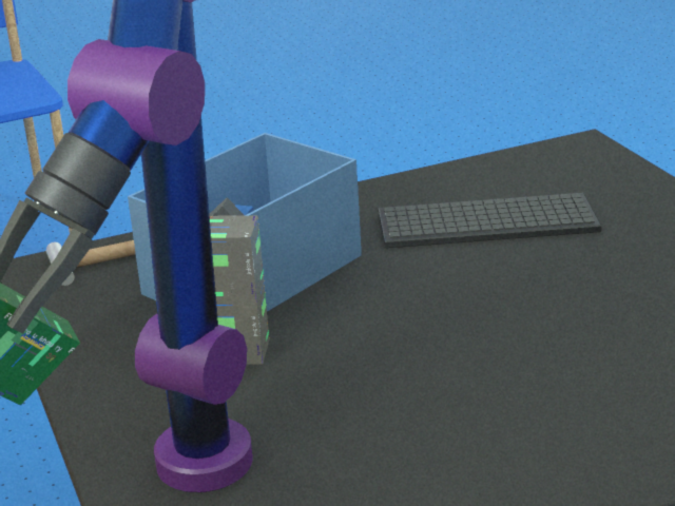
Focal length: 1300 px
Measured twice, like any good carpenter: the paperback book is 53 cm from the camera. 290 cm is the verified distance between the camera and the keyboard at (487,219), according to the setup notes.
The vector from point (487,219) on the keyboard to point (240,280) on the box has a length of 74 cm.
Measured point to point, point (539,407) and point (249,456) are 52 cm apart.
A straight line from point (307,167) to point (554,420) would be 87 cm long.
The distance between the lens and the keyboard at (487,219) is 290 cm.
